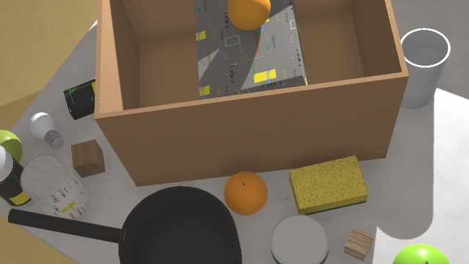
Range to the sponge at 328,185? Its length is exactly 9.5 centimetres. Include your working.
Physical size = 9.5 cm (your figure)
Endpoints: (293, 193), (363, 177)
Apparent size = √((363 − 293)² + (193 − 177)²) = 72 px
Focal length ≈ 580 px
Distance from the camera = focal length × physical size ÷ apparent size = 580 × 9.5 ÷ 72 = 76.5 cm
